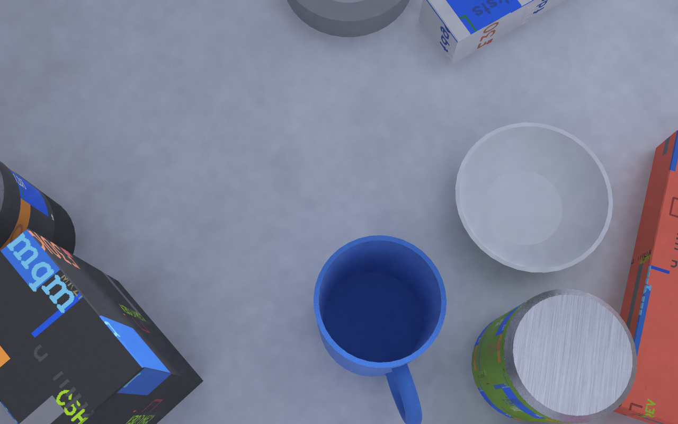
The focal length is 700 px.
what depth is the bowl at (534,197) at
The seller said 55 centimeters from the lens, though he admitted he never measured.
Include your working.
Physical size ~ 11.0 cm
Endpoints: (455, 197), (612, 197)
Size in the image = 612 - 455 = 157 px
Depth = focal length * physical size / size in the image = 700 * 11.0 / 157 = 49.0 cm
